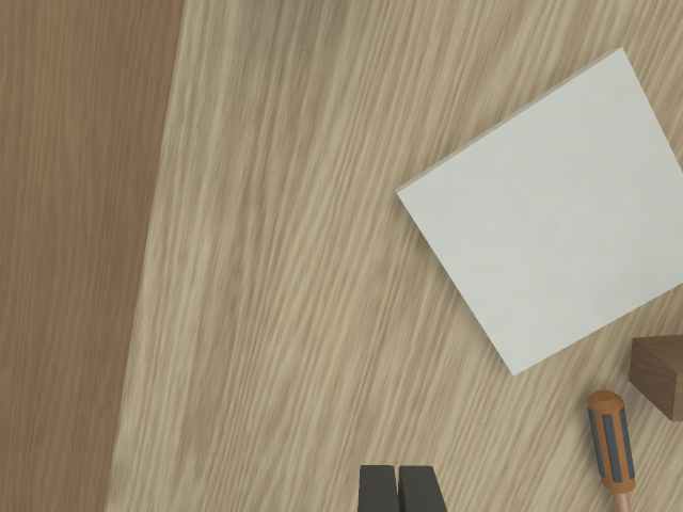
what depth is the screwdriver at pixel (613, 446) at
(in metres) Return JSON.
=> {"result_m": 0.228}
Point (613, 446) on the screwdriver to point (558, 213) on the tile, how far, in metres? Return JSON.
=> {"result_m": 0.114}
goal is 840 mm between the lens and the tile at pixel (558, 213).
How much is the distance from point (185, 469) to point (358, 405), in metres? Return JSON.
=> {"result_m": 0.096}
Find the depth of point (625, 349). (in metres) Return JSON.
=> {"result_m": 0.232}
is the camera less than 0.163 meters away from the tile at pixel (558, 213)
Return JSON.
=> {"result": false}
